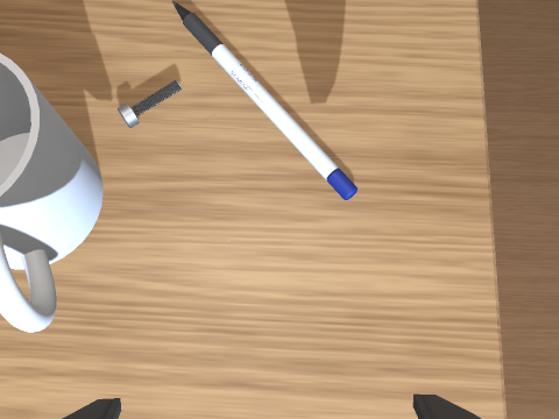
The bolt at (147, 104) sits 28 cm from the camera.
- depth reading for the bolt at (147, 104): 28 cm.
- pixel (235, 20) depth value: 30.2 cm.
